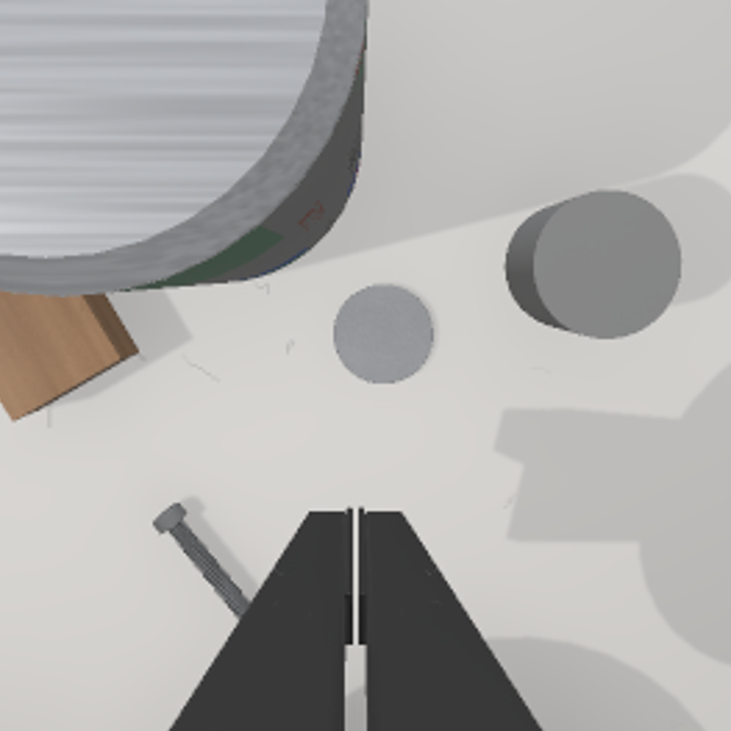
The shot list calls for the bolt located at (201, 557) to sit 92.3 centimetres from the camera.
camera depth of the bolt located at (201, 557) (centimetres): 21.6
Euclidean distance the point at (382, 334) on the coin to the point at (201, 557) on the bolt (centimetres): 6.7
